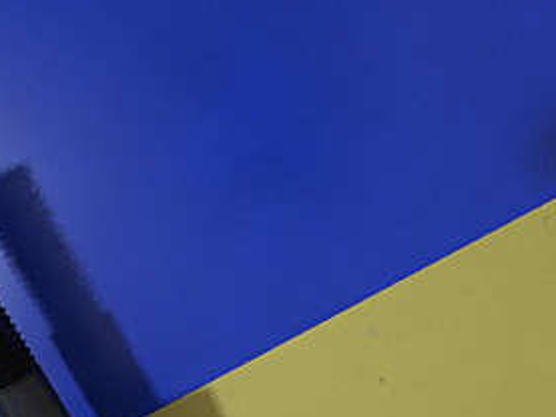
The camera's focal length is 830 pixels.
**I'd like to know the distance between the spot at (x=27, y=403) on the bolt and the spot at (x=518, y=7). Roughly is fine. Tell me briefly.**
About 16 cm, straight-line.

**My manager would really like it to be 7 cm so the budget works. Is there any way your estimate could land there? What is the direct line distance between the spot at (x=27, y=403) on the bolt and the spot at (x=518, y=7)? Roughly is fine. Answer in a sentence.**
They're about 16 cm apart.

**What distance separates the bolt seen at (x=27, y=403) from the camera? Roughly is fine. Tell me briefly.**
About 22 cm.

